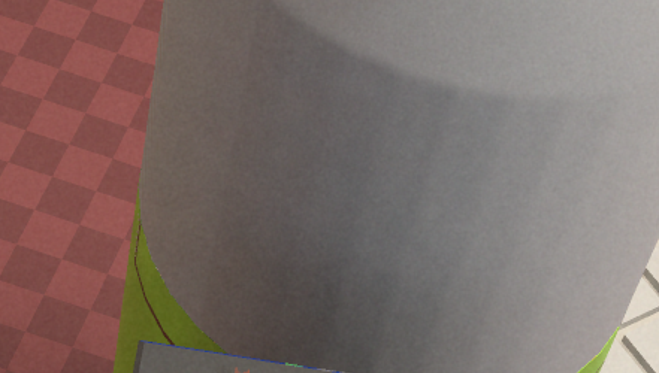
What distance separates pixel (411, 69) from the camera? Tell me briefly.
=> 265 mm from the camera.
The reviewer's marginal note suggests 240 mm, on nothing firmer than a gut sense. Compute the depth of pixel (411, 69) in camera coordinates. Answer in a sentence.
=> Its depth is about 265 mm.
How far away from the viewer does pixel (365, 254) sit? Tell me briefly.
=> Approximately 294 mm.
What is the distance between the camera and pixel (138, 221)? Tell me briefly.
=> Roughly 345 mm.
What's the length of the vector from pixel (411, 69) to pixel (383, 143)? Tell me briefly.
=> Around 15 mm, point to point.
